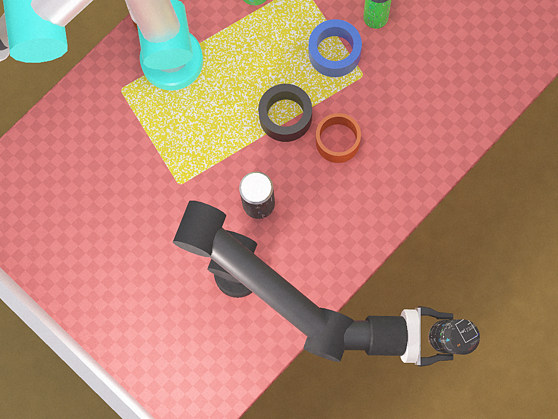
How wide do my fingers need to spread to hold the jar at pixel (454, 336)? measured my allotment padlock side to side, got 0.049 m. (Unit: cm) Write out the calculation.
Distance ≈ 197.7 cm
Opposite edges: (453, 319), (453, 353)
Span in the image = 353 - 319 = 34 px
Focal length ≈ 1120 px
Actual span = distance · span in the image / focal length = 197.7 · 34 / 1120 = 6.0 cm
